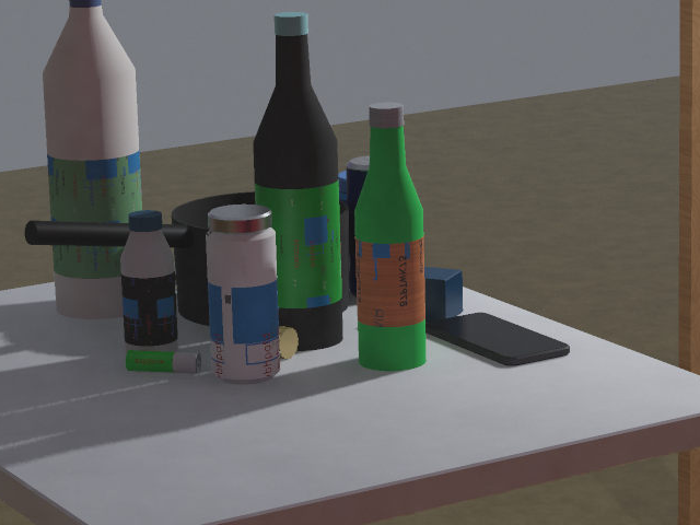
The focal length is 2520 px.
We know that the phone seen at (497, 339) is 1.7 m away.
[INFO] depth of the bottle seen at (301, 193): 1.68 m
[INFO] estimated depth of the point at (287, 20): 1.67 m
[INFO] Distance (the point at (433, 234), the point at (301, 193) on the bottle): 3.02 m
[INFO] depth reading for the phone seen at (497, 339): 1.7 m
